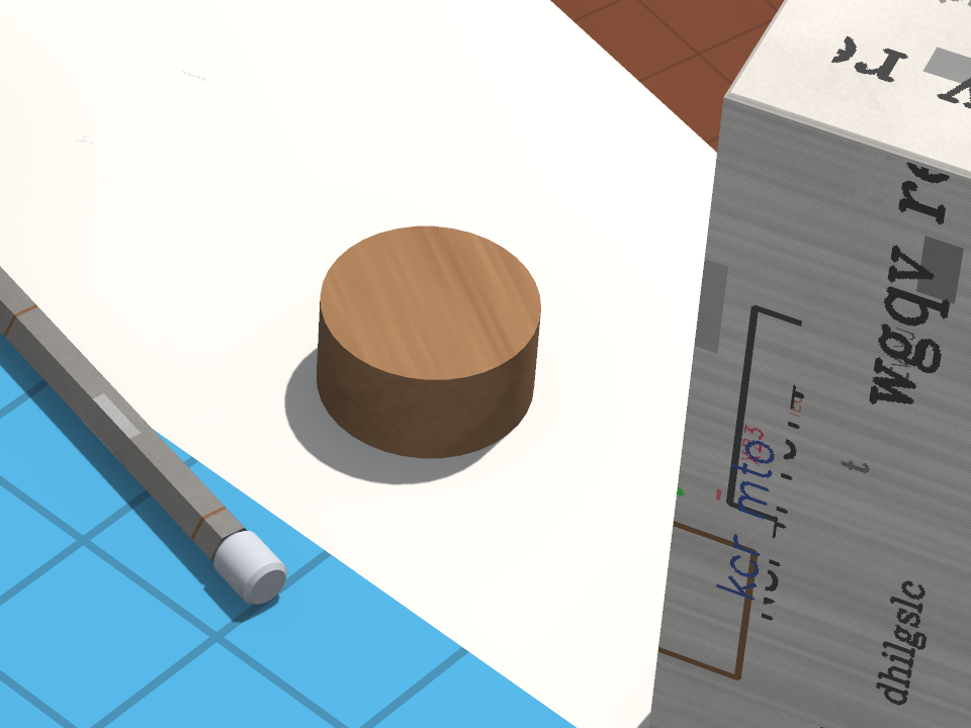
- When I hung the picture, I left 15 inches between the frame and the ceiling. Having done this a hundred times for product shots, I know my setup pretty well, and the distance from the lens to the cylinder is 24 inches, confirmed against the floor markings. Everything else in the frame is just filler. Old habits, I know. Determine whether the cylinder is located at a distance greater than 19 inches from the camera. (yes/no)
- yes
